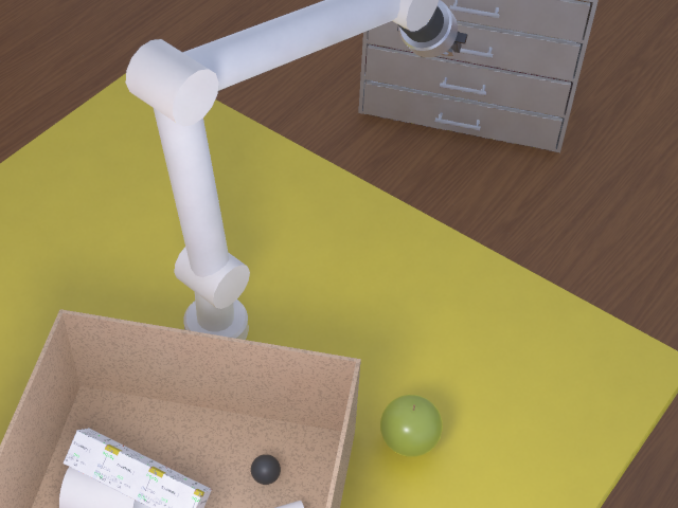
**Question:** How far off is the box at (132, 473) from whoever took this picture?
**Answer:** Seen from the camera, the box at (132, 473) lies at a depth of 134 cm.

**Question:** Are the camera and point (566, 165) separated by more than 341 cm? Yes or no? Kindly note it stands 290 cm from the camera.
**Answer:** no

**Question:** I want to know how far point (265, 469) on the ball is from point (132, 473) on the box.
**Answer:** The direct distance between point (265, 469) on the ball and point (132, 473) on the box works out to 19 cm.

